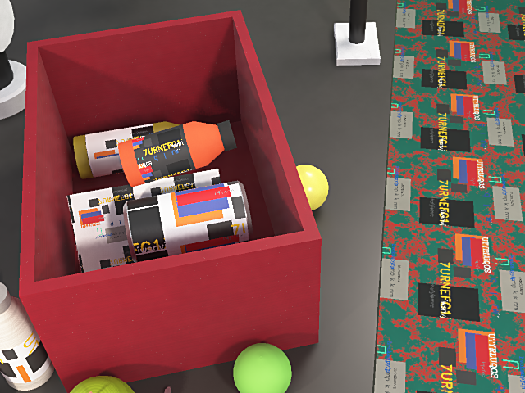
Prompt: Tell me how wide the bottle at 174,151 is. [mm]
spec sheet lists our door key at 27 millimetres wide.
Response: 47mm

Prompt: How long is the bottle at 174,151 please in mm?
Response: 116mm

